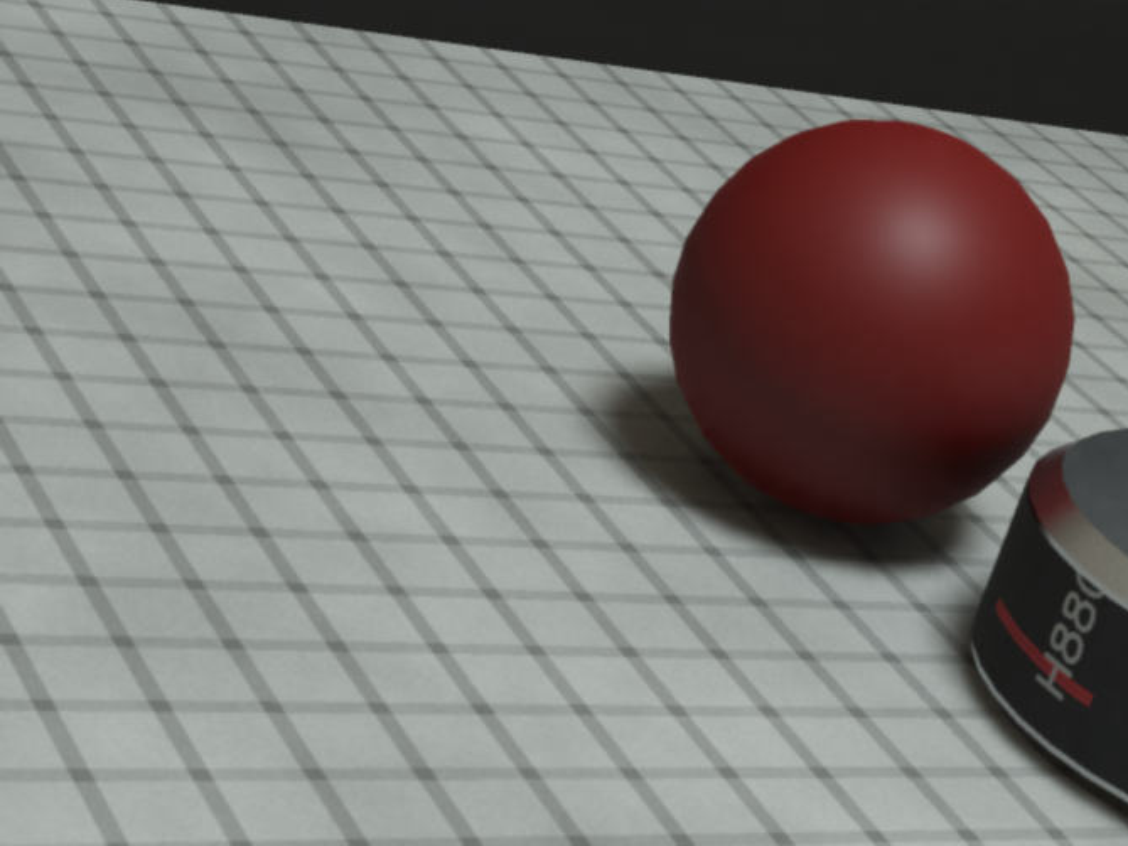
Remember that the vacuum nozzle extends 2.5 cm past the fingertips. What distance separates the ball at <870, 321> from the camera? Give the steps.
Real size: about 6.5 cm
Endpoints: (670, 321), (1073, 321)
Size in the image = 1073 - 670 = 403 px
Focal length: about 3090 px
Depth = focal length * real size / size in the image = 3090 * 6.5 / 403 = 49.8 cm
